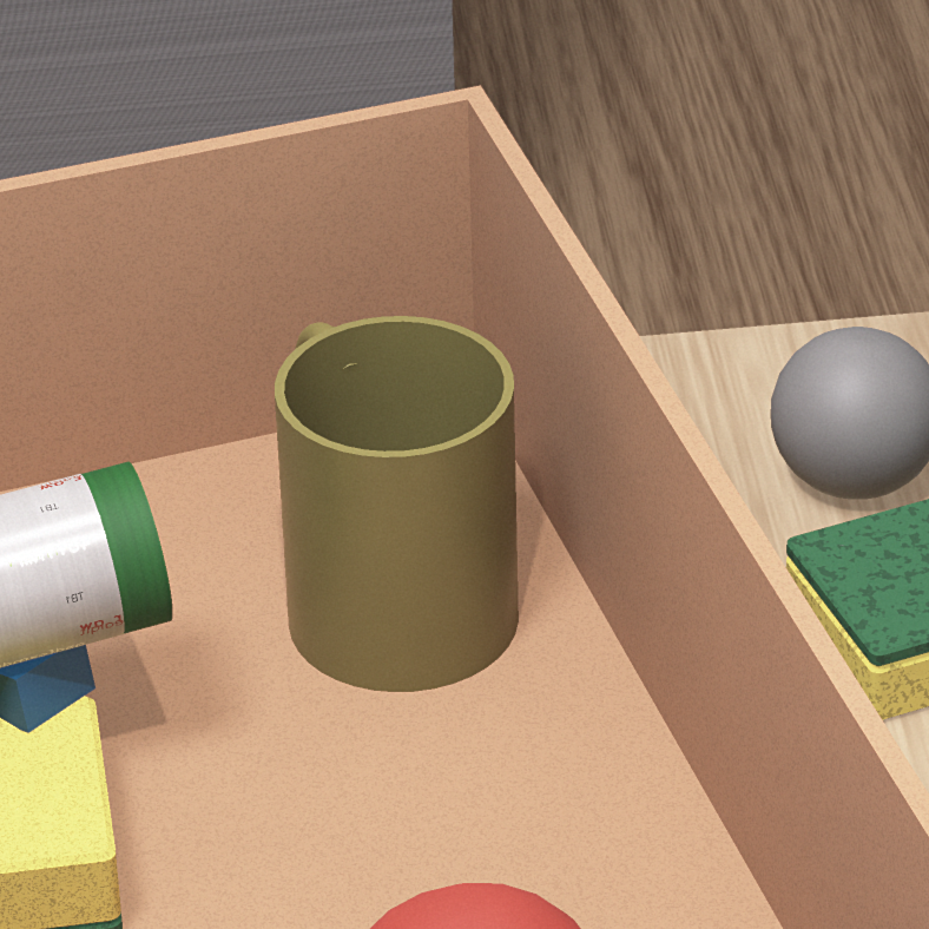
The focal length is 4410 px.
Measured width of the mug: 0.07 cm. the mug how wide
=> About 0.07 m, going by the photo. Is 0.07 cm a typo?
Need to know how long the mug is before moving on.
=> about 0.12 m
